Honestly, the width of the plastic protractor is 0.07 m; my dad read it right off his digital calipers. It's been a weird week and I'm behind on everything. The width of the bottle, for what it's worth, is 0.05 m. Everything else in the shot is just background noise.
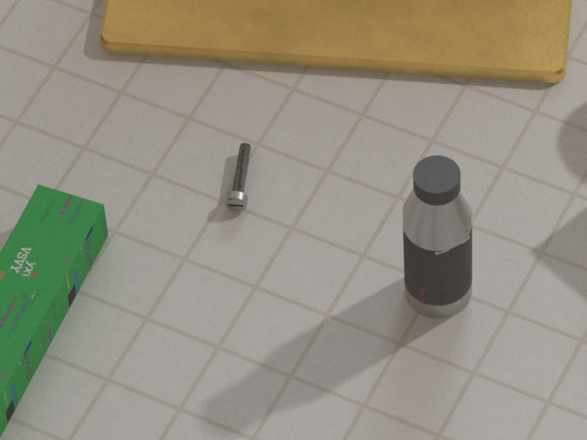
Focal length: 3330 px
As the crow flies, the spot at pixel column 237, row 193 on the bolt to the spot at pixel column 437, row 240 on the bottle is 0.2 m.
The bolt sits 2.55 m from the camera.
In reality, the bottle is 0.05 m wide.
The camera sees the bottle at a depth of 2.42 m.
